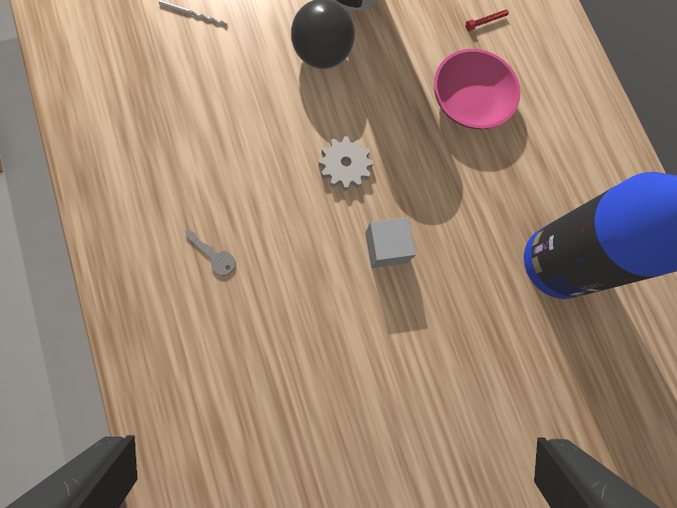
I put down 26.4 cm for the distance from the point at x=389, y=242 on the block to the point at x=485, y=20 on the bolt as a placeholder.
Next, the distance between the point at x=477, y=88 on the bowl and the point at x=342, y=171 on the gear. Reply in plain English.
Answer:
Roughly 15.7 cm in a straight line.
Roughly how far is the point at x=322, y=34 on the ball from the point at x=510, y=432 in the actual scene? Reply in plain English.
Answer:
~36.2 cm
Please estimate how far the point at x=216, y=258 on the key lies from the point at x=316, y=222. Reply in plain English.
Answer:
Estimated: 8.9 cm.
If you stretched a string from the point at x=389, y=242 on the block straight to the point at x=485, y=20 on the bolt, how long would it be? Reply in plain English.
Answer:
Just about 25.7 cm.
